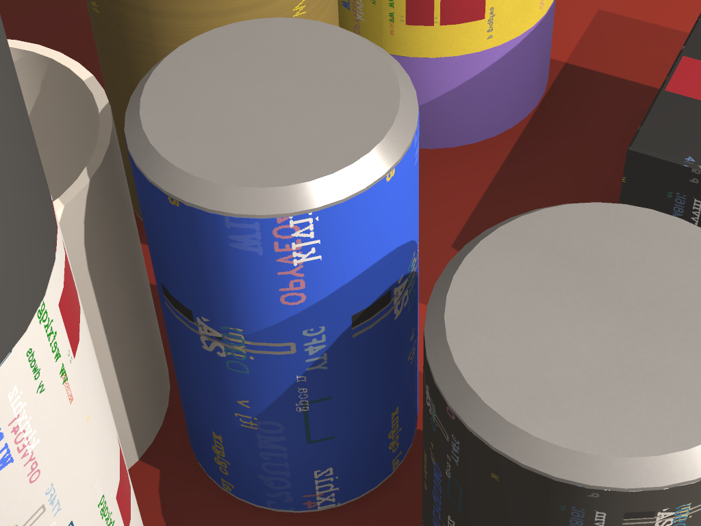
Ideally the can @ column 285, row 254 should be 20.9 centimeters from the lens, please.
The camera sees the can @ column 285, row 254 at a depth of 28.6 centimeters.
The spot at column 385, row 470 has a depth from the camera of 36.3 centimeters.
